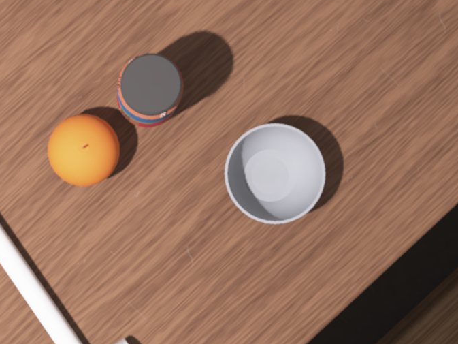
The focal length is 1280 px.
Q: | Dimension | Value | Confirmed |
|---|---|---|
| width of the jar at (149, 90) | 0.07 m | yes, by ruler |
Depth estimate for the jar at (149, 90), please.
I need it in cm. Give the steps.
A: Physical size ≈ 7.0 cm, as given
Endpoints: (117, 90), (183, 90)
Size in pixels = 183 - 117 = 66 px
Distance = focal length × physical size / size in pixels = 1280 × 7.0 / 66 = 135.8 cm
